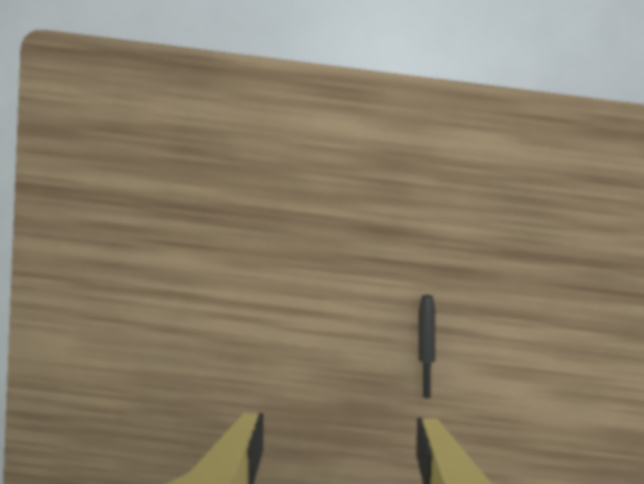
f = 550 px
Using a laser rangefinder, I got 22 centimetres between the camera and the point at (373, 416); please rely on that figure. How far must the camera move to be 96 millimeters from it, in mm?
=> 124
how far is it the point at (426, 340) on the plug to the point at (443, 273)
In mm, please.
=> 27
